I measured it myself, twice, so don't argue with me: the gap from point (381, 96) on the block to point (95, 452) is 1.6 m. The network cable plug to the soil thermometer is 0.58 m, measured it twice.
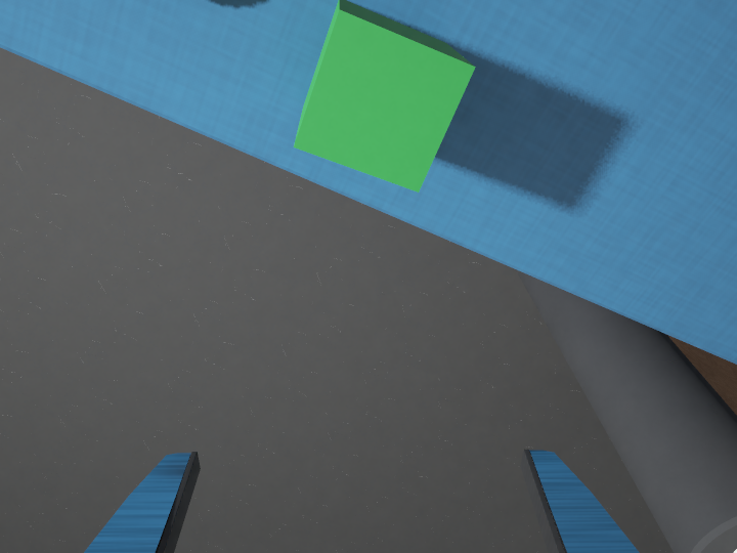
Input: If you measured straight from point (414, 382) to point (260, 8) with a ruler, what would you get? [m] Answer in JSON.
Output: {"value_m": 1.294}
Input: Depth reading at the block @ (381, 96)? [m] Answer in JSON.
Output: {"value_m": 0.176}
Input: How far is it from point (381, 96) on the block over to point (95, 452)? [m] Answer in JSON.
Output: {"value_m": 1.6}
